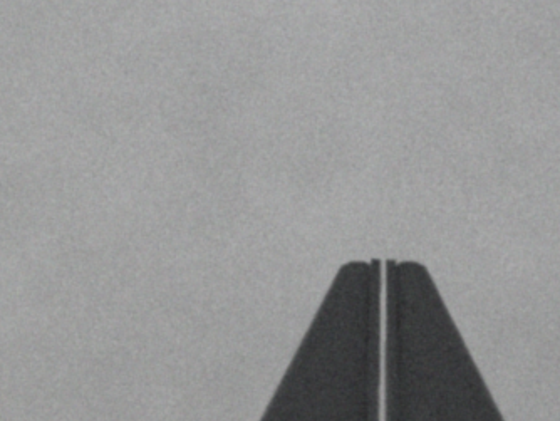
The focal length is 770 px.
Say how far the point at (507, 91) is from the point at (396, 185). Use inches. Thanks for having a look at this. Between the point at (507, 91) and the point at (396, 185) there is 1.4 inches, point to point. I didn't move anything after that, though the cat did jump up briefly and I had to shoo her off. 1.4 inches.
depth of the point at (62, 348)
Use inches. 7.1 inches.
